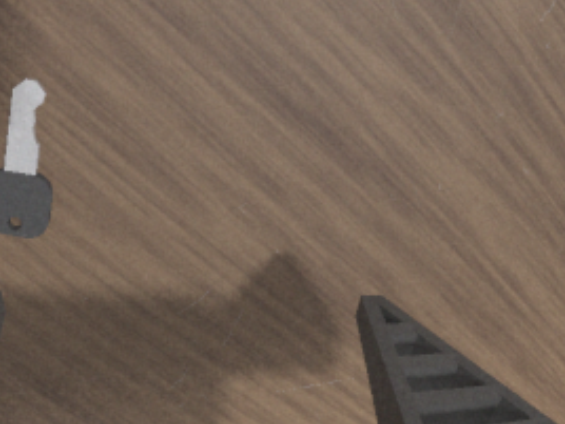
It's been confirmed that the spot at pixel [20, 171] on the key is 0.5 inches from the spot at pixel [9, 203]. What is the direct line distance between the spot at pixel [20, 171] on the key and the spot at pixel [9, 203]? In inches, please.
0.5 inches
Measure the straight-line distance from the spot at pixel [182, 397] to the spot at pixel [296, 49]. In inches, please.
I get 5.9 inches.
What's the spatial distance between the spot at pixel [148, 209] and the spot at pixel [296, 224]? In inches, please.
It comes to 2.2 inches.
